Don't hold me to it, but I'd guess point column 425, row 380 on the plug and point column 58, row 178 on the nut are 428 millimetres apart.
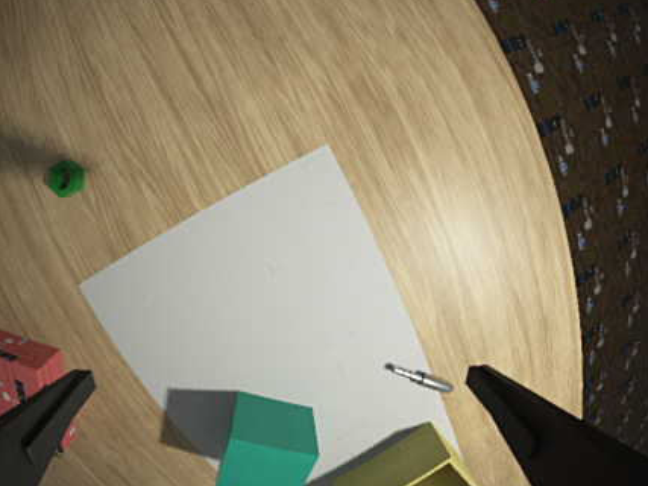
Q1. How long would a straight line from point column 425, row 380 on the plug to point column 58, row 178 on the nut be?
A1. Roughly 336 millimetres in a straight line.

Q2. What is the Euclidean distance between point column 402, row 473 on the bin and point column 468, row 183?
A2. Straight line: 252 millimetres.

